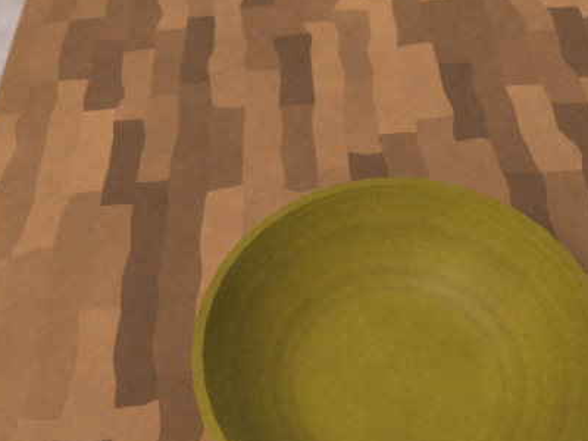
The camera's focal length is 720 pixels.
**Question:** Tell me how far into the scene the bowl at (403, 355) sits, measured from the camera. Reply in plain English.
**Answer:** Somewhere near 215 mm.

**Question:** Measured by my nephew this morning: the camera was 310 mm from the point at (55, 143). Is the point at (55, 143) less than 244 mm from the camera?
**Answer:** no

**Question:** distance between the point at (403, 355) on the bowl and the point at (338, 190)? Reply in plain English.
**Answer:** 57 mm

